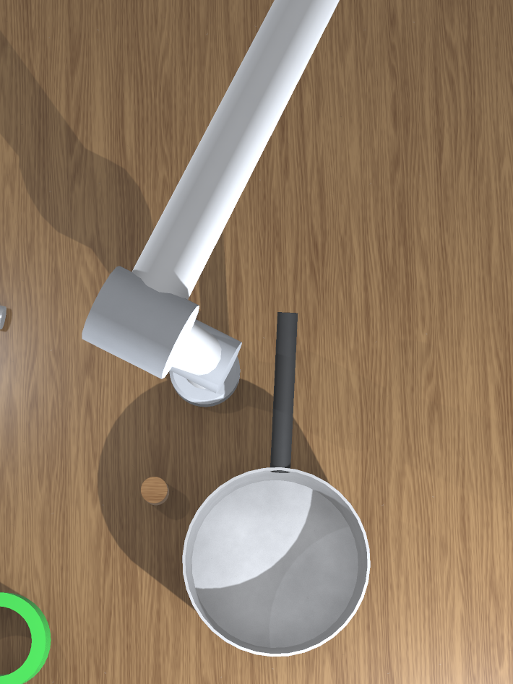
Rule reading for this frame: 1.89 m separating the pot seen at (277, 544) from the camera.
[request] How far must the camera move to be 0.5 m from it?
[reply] 1.39 m
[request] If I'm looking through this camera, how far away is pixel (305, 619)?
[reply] 1.88 m
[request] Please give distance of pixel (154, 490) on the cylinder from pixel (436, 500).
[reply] 0.32 m
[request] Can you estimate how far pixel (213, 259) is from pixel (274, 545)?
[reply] 0.34 m
